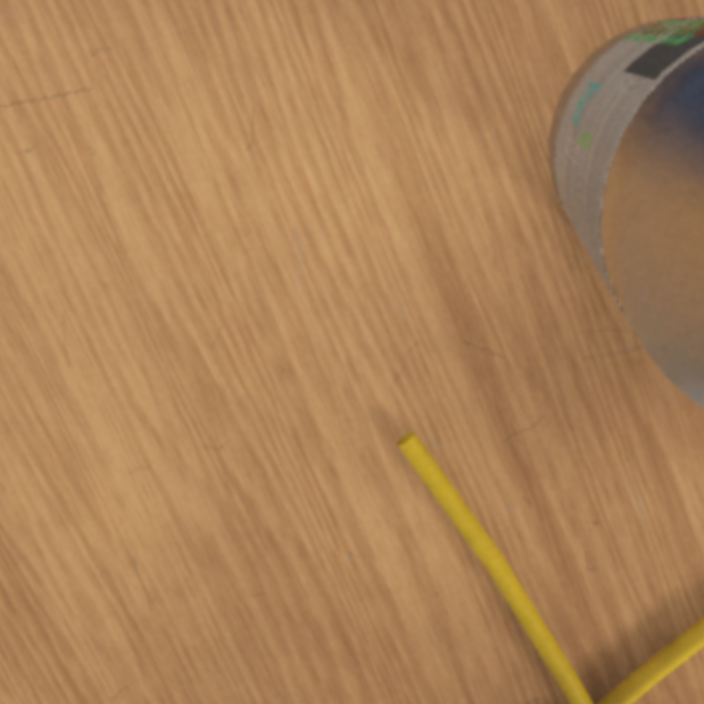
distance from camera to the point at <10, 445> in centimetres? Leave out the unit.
24.1
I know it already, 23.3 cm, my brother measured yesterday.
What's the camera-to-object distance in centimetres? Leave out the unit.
23.3
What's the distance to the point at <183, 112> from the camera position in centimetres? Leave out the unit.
20.3
